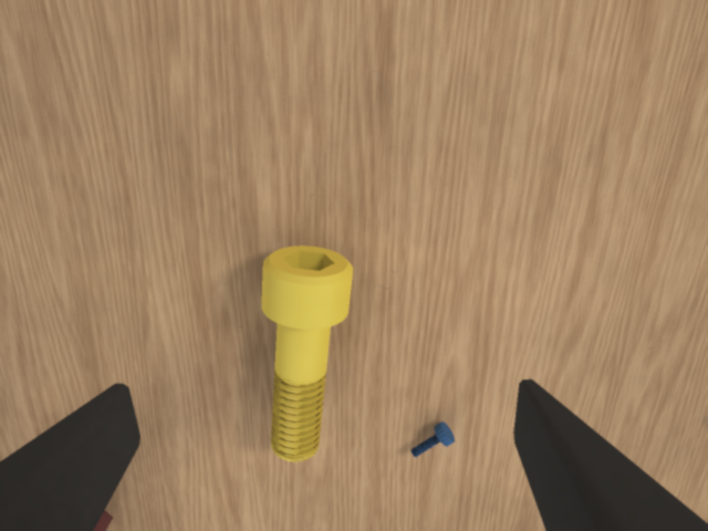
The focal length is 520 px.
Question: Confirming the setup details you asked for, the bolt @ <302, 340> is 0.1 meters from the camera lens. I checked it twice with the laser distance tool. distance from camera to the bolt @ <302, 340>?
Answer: 0.1 meters

